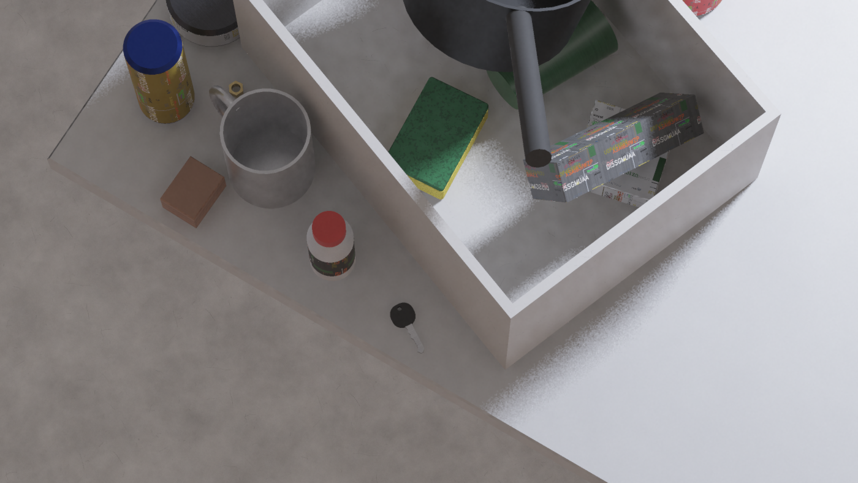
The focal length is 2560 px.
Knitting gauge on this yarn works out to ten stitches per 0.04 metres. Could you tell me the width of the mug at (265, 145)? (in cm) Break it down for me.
Depth: about 235.1 cm
Endpoints: (223, 152), (311, 131)
Apparent size = sqrt((311 - 223)^2 + (152 - 131)^2) = 90 px
Real size = depth * apparent size / focal length = 235.1 * 90 / 2560 = 8.3 cm
